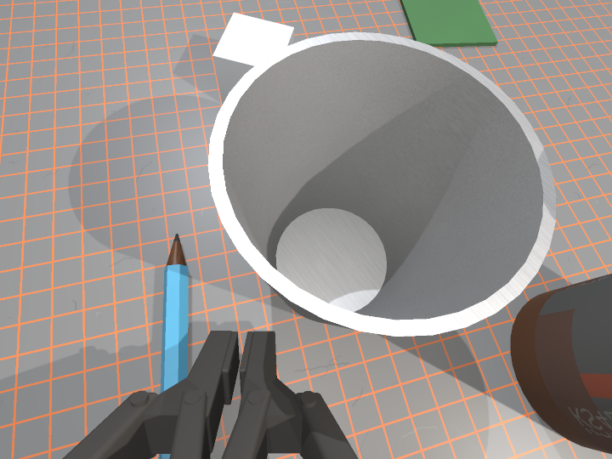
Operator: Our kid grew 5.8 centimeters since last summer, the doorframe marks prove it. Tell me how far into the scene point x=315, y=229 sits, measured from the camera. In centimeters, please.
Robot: 15.5 centimeters
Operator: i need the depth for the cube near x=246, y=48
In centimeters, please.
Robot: 15.8 centimeters
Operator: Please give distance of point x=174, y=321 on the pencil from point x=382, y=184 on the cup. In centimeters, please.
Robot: 9.8 centimeters
